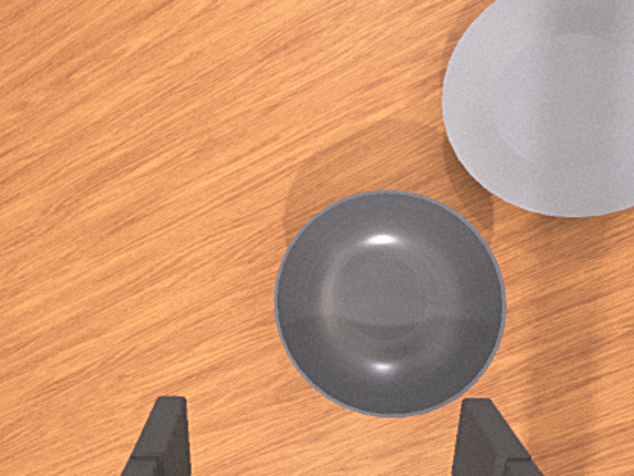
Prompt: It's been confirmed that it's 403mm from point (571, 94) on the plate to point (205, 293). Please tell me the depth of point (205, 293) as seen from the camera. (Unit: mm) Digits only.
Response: 472

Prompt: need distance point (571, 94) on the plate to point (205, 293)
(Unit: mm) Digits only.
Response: 403

